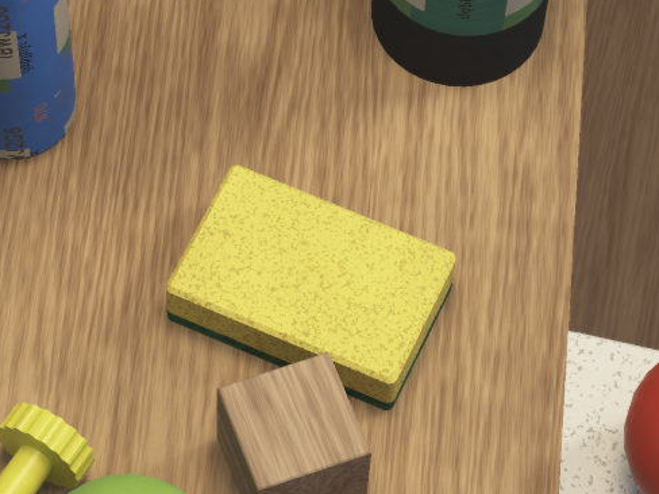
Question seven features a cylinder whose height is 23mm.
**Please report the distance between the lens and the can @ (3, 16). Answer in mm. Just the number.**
1130

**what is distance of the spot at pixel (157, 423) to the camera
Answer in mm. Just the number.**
1172

